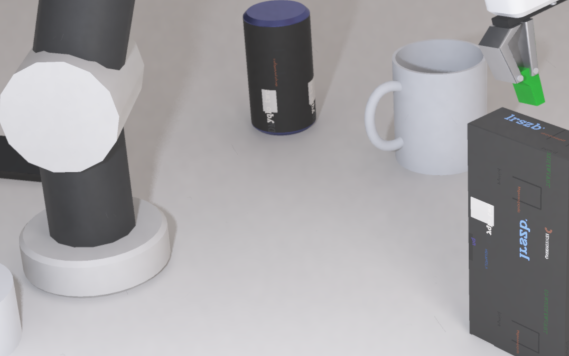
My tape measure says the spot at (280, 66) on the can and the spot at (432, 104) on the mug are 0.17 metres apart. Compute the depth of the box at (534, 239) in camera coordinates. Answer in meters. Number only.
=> 1.029
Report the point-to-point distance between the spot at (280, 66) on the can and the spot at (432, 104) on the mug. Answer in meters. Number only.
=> 0.17
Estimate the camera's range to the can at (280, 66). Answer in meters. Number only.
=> 1.422
